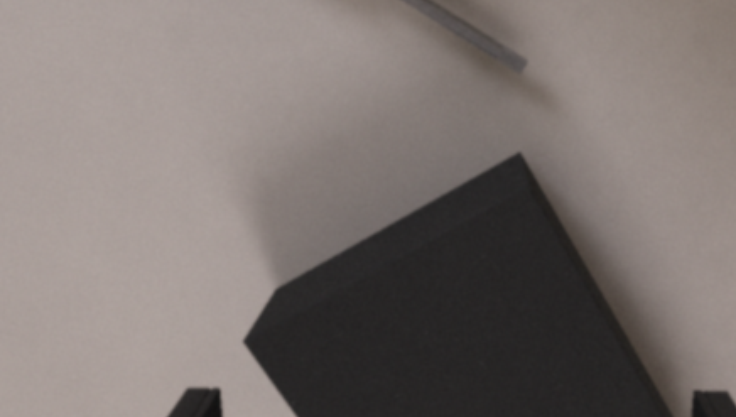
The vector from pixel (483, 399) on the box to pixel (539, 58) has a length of 12 cm.
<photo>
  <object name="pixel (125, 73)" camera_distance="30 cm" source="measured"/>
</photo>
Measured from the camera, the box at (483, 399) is 26.6 cm away.
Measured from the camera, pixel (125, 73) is 30 cm away.
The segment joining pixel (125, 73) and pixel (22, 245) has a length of 8.3 cm.
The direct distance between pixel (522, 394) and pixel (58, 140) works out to 19.5 cm.
